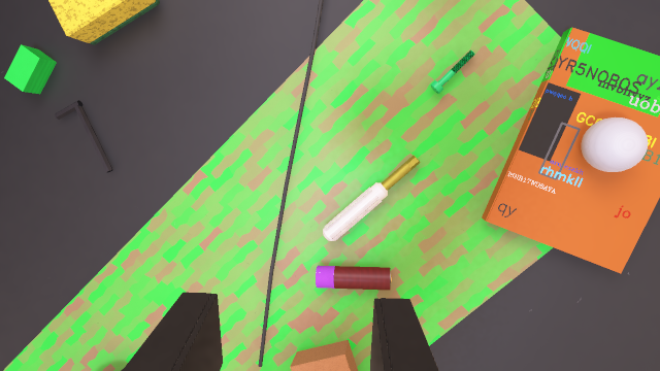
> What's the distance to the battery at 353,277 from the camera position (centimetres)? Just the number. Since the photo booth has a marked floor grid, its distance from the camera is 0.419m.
41.9
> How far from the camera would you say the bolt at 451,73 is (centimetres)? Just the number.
39.8
